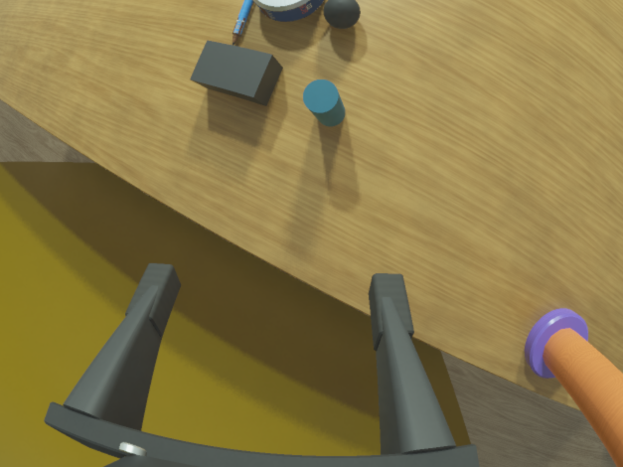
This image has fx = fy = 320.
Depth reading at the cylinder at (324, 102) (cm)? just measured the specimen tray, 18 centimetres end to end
About 26.3 centimetres.
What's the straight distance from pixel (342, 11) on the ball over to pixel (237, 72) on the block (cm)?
Roughly 12.4 centimetres.
